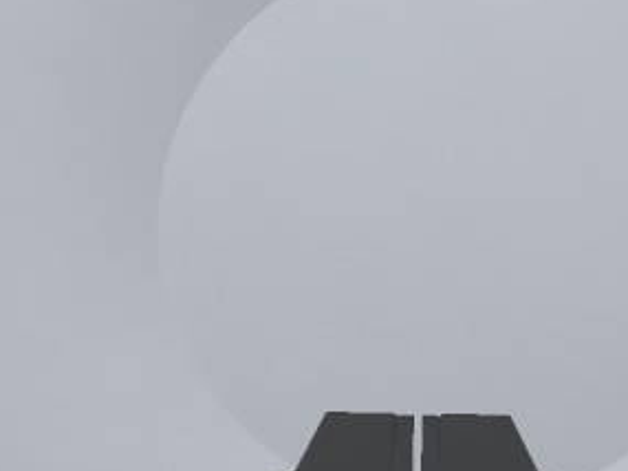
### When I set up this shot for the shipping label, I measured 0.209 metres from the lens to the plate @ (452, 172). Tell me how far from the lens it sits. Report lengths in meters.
0.209

